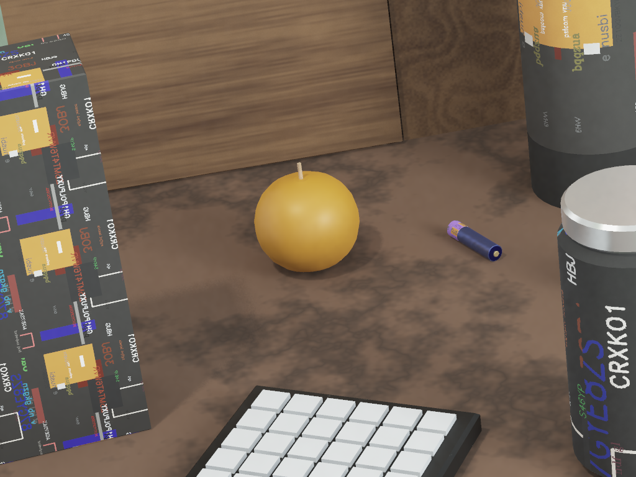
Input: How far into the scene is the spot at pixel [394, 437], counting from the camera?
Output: 1121 mm
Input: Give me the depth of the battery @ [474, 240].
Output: 1312 mm
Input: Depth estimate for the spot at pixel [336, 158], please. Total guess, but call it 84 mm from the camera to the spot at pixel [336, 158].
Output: 1454 mm
